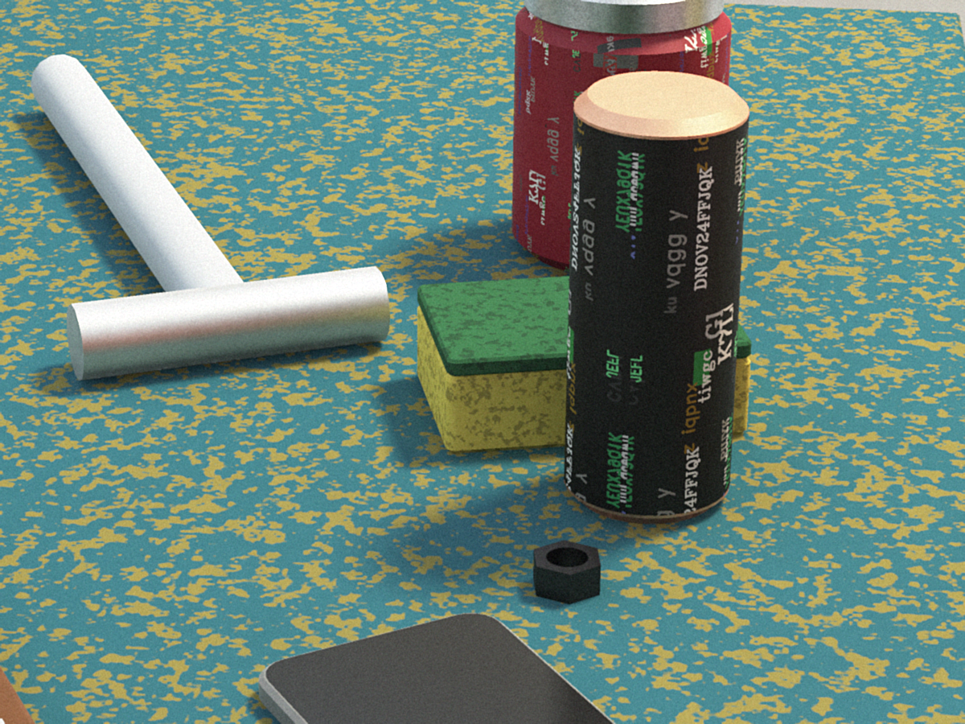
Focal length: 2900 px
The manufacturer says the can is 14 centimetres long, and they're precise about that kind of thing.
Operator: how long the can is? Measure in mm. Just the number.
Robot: 140
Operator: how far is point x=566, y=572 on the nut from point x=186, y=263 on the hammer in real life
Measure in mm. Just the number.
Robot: 245
